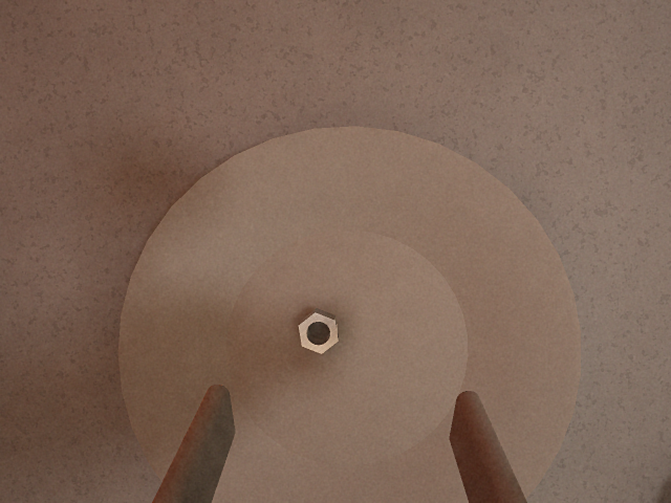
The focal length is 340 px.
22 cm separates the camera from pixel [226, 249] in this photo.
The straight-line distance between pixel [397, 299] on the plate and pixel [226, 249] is 12 cm.
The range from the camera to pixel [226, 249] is 22 cm.
